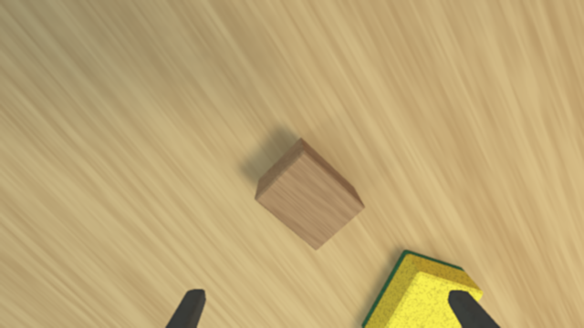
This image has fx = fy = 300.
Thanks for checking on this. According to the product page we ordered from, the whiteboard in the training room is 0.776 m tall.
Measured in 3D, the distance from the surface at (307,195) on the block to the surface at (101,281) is 0.217 m.
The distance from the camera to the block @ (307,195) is 0.213 m.
